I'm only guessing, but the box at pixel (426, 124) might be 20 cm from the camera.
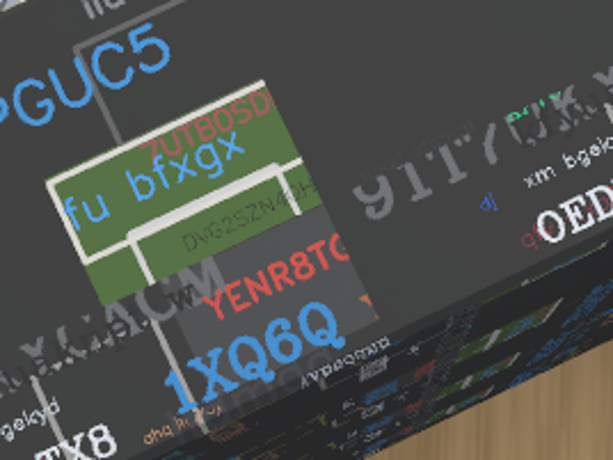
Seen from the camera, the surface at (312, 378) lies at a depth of 15 cm.
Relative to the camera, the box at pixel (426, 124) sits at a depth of 15 cm.
